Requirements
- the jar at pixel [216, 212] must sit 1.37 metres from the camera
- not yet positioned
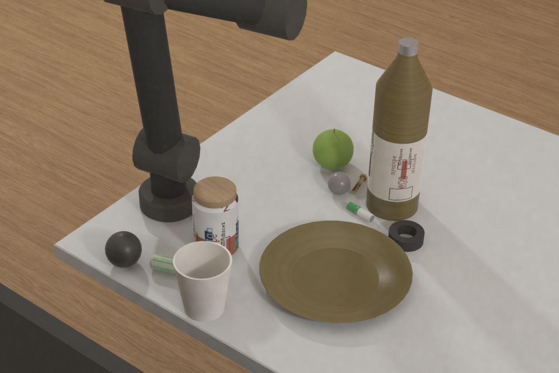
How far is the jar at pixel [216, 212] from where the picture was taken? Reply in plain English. Relative to the camera, the jar at pixel [216, 212] sits at a depth of 1.56 metres.
